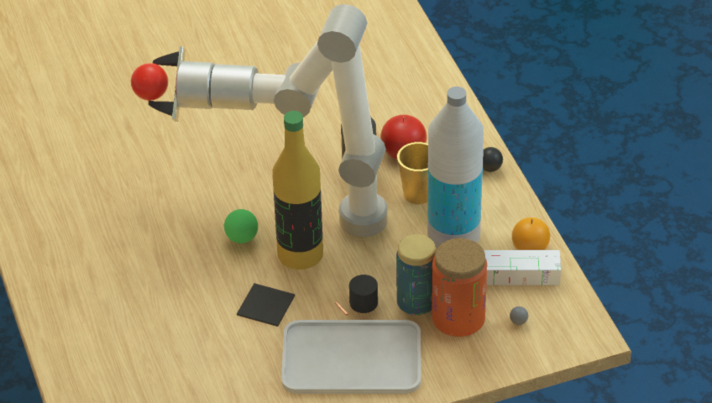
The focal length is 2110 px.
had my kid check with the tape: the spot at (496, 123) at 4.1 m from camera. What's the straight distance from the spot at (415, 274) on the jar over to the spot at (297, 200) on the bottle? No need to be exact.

0.2 m

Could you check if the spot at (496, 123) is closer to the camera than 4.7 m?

yes

